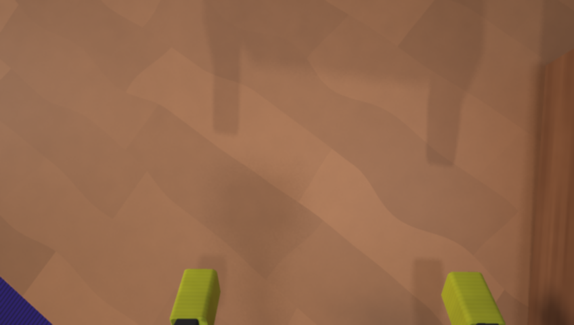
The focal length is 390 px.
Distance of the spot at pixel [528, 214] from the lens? ~15.9 cm
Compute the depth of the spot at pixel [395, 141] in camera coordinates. ~16.7 cm
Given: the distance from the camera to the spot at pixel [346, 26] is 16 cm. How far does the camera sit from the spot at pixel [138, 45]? ~17 cm
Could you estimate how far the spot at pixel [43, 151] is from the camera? ~17 cm
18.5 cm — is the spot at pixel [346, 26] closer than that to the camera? Yep
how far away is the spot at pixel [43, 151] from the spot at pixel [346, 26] ~14.1 cm
